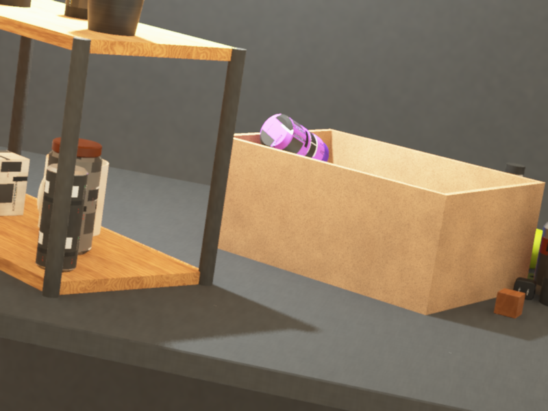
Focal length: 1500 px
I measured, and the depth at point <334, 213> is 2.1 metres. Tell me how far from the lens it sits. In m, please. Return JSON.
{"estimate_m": 2.1}
